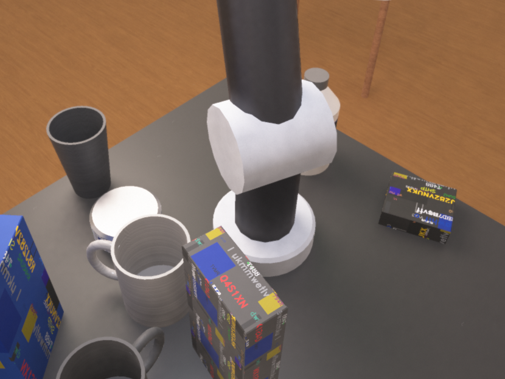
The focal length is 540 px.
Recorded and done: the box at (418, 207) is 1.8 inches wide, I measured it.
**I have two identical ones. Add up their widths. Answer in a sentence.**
That comes to 3.6 inches.

